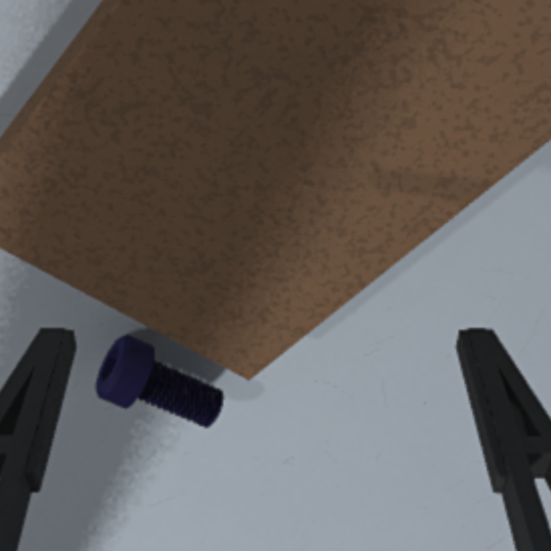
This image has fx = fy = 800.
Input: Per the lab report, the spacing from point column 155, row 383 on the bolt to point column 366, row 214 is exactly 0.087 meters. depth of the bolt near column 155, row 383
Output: 0.23 meters
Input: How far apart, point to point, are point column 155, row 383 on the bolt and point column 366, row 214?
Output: 0.087 meters
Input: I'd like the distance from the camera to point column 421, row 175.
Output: 0.168 meters
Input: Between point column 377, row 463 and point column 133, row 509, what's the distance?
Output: 0.089 meters
